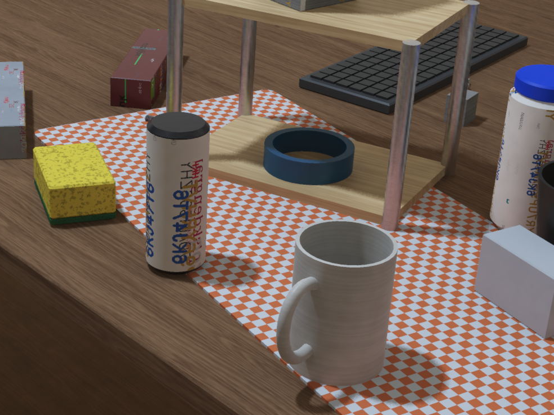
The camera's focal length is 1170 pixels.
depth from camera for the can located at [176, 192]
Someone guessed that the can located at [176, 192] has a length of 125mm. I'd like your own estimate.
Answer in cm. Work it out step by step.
Real size: about 14.0 cm
Edges: (175, 274), (178, 112)
Apparent size = sqrt((178 - 175)^2 + (274 - 112)^2) = 162 px
Depth = focal length * real size / apparent size = 1170 * 14.0 / 162 = 101.1 cm
